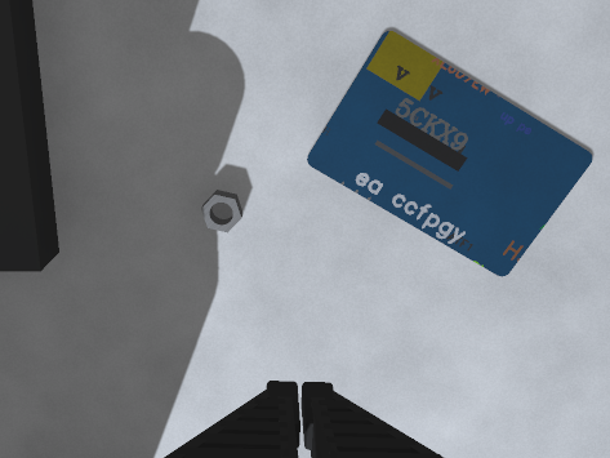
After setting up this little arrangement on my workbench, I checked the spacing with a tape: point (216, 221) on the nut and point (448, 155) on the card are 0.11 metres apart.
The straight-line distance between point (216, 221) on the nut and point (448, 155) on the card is 0.11 metres.
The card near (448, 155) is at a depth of 0.31 metres.
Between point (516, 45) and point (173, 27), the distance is 0.149 metres.
